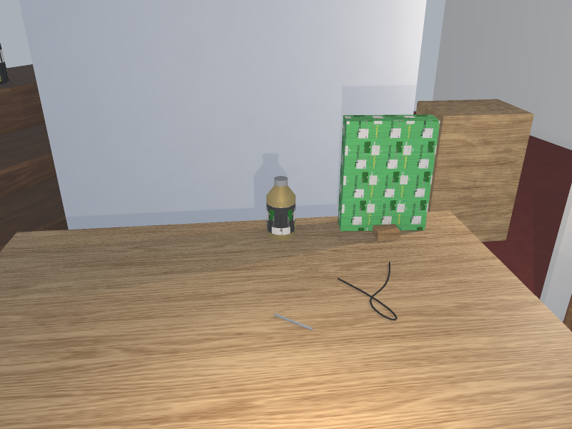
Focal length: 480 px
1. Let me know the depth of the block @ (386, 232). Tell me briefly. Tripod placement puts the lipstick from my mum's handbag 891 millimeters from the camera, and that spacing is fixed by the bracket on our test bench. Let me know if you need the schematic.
Maybe 1069 millimeters.
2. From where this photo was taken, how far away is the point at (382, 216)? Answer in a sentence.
I'd say 1104 millimeters.
